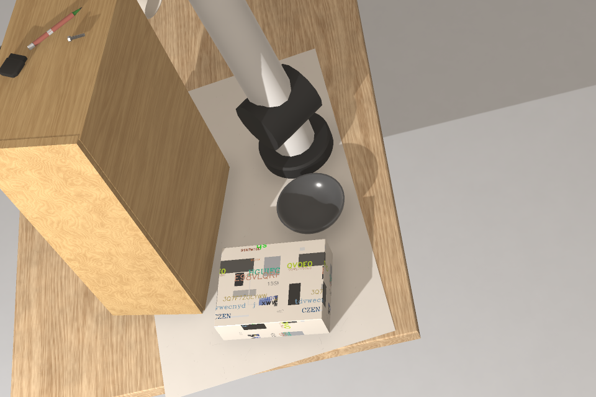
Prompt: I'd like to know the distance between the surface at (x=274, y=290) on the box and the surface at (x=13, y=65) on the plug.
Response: 58 cm.

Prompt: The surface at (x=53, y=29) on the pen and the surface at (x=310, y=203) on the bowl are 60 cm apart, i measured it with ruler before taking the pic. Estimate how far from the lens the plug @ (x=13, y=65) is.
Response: 165 cm.

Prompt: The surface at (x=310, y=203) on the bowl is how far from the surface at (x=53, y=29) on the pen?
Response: 60 cm.

